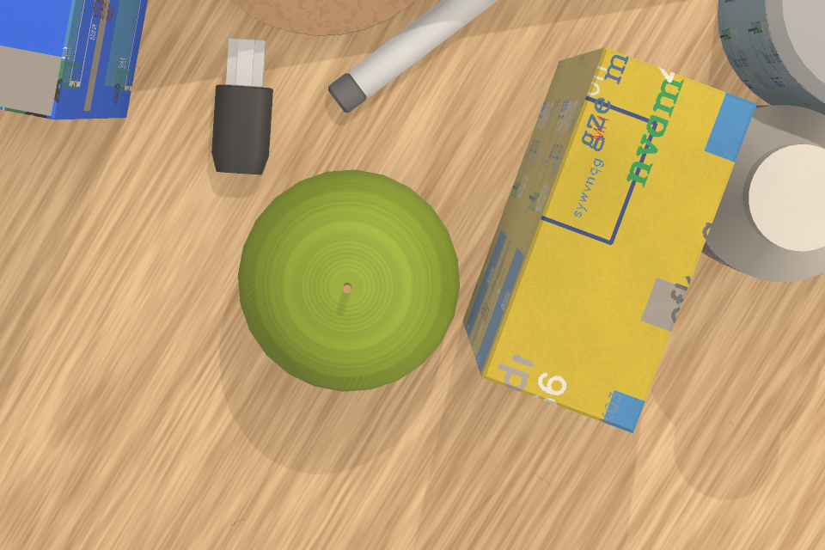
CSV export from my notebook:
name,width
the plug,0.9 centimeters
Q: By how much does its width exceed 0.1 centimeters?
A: 0.8 centimeters
